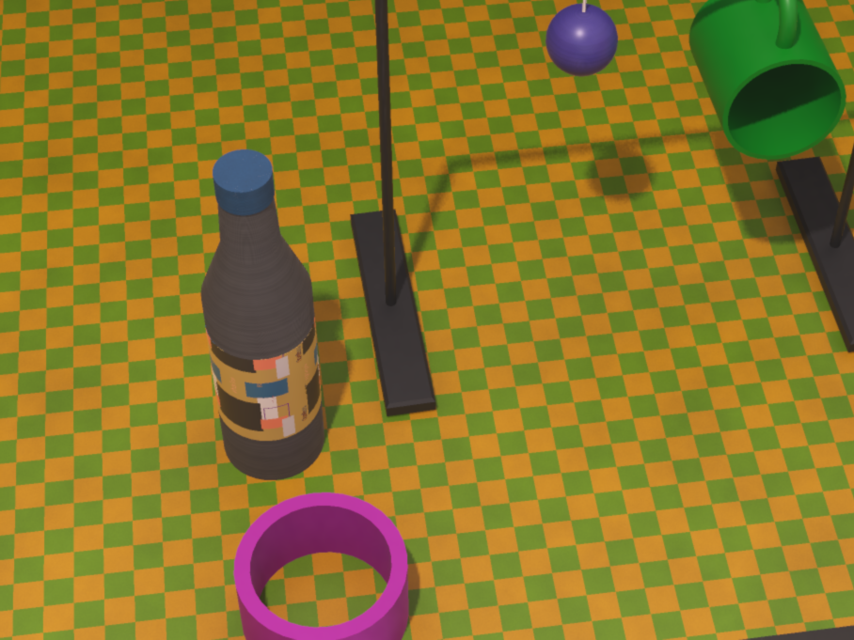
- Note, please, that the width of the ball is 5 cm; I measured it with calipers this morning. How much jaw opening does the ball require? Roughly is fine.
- 5 cm
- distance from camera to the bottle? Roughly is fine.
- 126 cm
